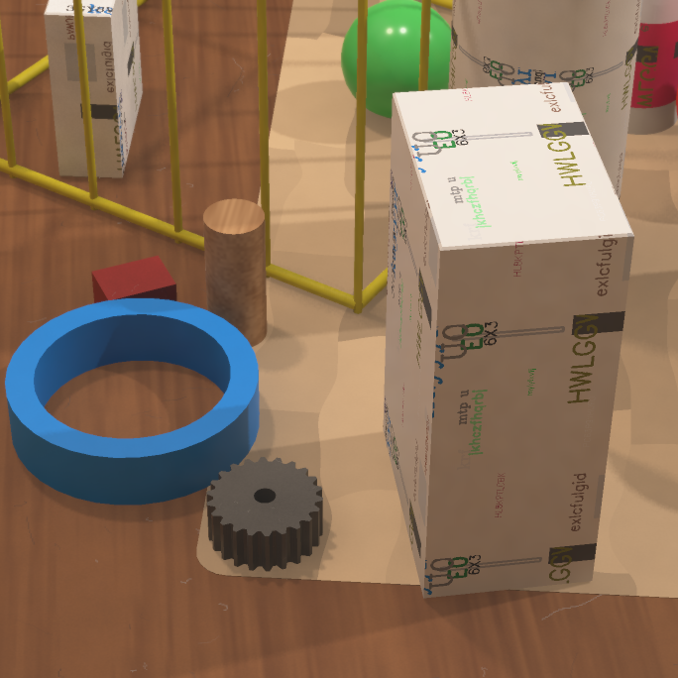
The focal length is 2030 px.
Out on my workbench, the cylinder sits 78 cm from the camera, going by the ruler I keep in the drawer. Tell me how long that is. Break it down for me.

Distance from the camera = 78.0 cm, as given
Opposite edges: (233, 199), (236, 327)
Span in the image = sqrt((236 - 233)^2 + (327 - 199)^2) = 128 px
Real span = distance from the camera * span in the image / focal length = 78.0 * 128 / 2030 = 4.9 cm
